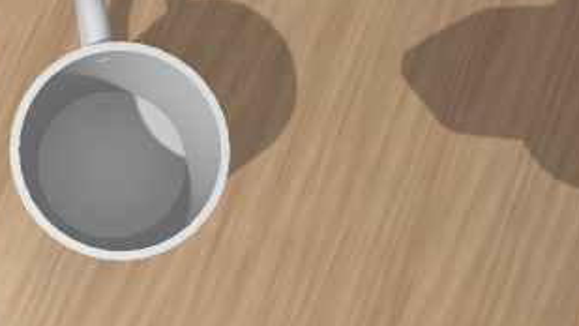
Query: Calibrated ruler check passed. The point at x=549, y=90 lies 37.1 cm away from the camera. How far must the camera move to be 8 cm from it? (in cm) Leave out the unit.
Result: 29.1
